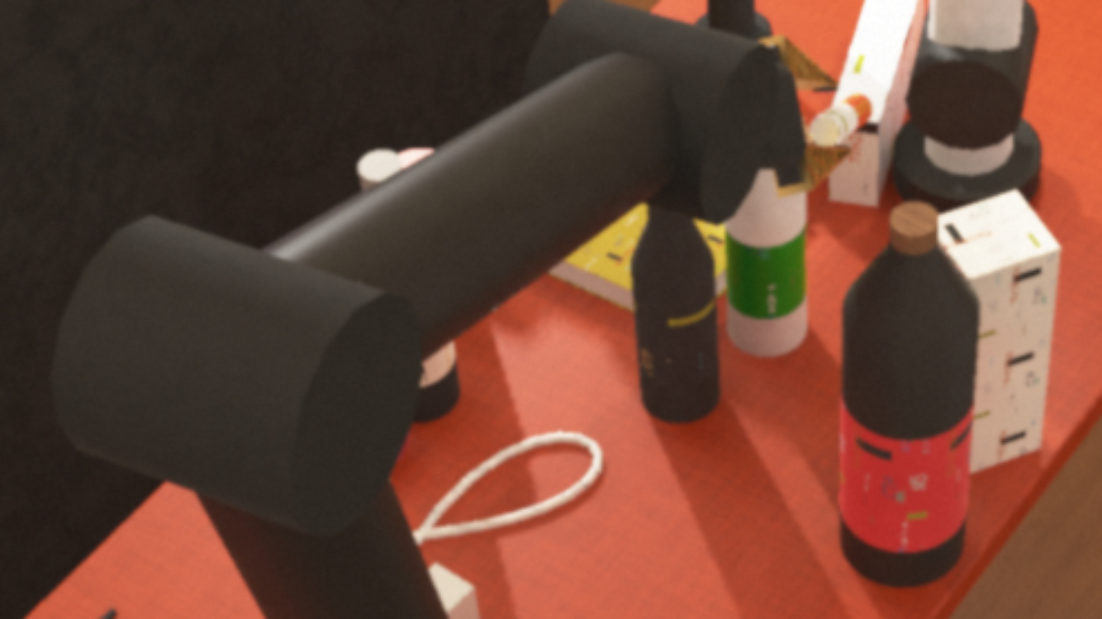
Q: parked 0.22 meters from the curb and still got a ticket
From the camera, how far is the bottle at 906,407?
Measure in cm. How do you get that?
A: Actual size ≈ 8.5 cm
Endpoints: (842, 390), (974, 398)
Size in the image = √((974 - 842)² + (398 - 390)²) = 132 px
Focal length ≈ 2530 px
Depth = focal length × actual size / size in the image = 2530 × 8.5 / 132 = 162.9 cm
